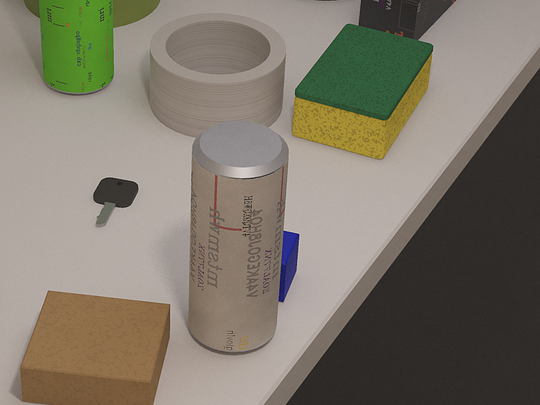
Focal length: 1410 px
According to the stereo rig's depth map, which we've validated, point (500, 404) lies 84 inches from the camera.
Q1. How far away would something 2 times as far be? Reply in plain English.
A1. It works out to 168 inches.

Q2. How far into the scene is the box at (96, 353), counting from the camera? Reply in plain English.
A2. 31 inches from the camera.

